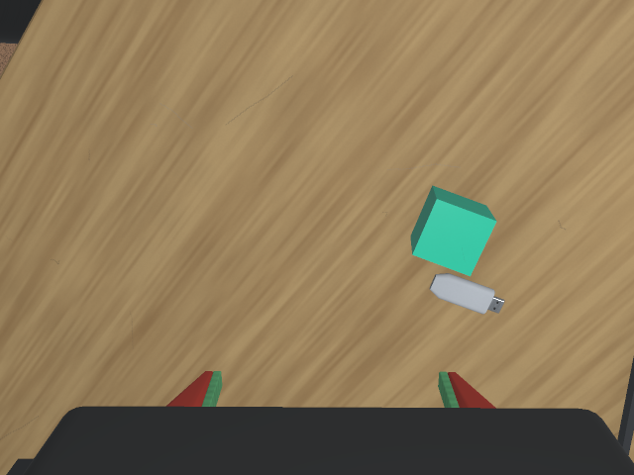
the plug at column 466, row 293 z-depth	11.5 inches
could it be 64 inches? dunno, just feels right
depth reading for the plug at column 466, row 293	11.5 inches
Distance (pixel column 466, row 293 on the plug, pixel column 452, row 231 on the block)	1.9 inches
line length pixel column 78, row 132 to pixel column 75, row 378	6.1 inches
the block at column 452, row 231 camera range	10.2 inches
